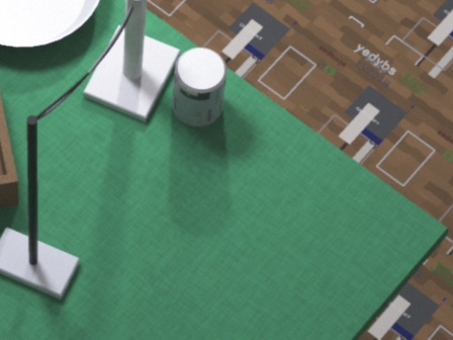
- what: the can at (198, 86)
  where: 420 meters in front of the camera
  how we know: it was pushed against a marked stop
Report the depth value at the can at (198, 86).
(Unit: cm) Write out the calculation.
420 meters can't be right, so I'll go by the picture.
Physical span ≈ 7.0 cm
Endpoints: (174, 84), (223, 89)
Apparent span = √((223 - 174)² + (89 - 84)²) = 49 px
Focal length ≈ 2540 px
Depth = focal length × physical span / apparent span = 2540 × 7.0 / 49 = 362.9 cm
